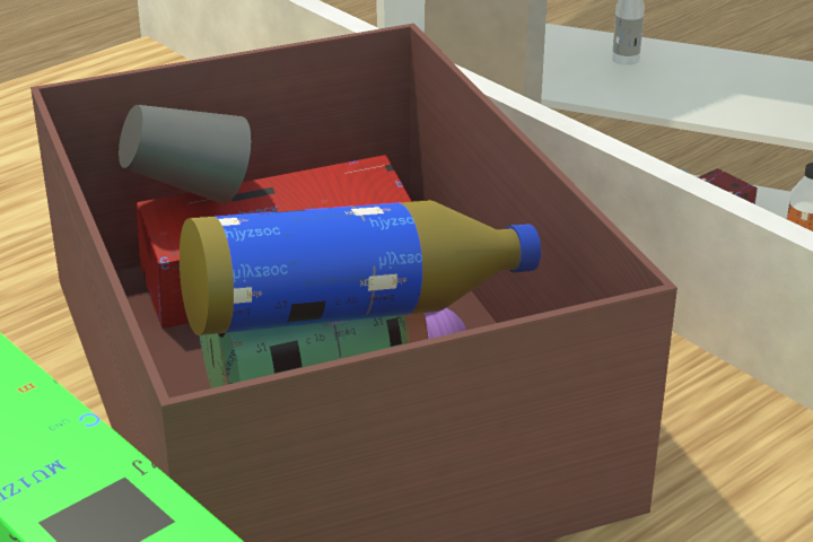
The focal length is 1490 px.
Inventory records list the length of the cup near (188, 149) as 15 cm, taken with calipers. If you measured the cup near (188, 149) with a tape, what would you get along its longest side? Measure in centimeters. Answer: 15 cm
